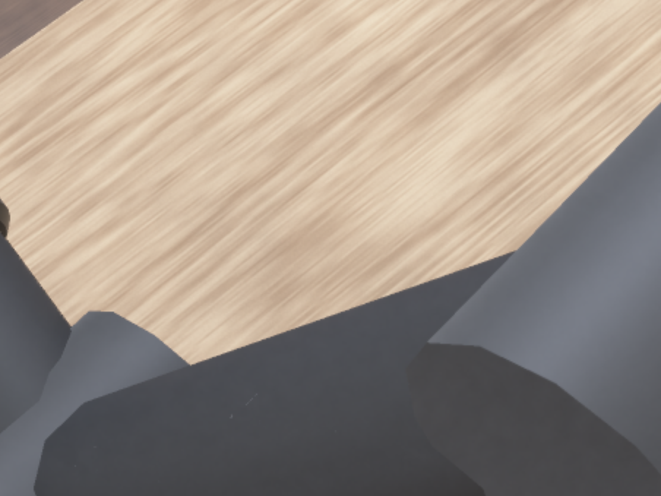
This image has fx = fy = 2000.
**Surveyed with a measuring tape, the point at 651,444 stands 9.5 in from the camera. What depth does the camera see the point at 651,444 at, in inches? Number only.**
9.5

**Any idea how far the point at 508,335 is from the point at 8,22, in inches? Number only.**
46.5

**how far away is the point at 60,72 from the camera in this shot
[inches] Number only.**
26.2

